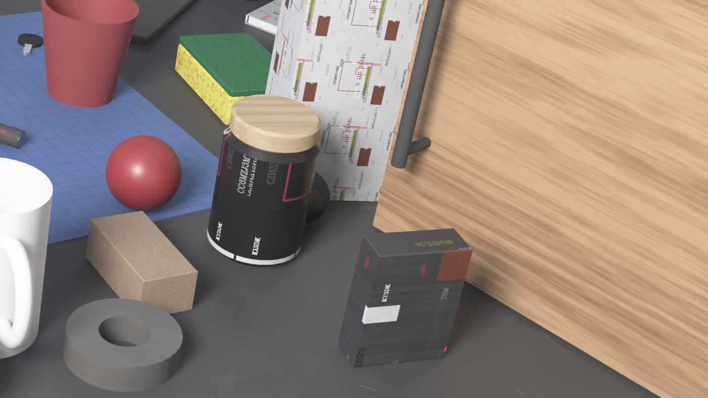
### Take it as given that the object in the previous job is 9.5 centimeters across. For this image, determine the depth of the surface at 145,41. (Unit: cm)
130.2 centimeters

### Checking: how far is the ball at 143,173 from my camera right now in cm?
102.1 centimeters

